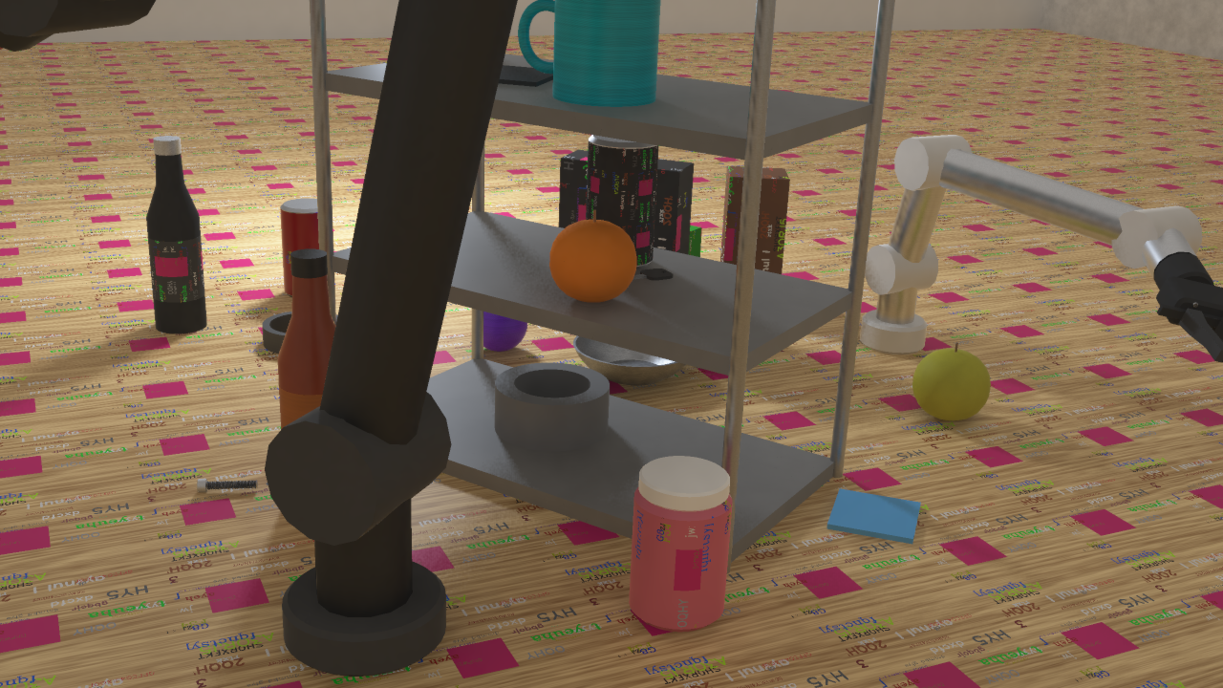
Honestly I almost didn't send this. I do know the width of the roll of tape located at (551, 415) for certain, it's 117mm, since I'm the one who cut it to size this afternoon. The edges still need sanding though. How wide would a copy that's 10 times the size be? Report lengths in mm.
1170mm
